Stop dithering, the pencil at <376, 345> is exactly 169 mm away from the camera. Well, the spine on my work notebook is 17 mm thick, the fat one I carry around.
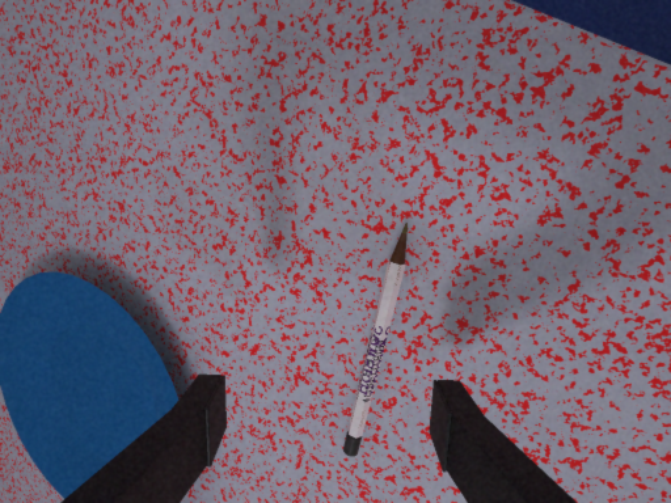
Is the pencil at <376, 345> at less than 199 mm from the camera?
yep
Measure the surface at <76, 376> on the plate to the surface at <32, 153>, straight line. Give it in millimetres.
133 mm
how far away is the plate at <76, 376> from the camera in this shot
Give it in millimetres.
262 mm
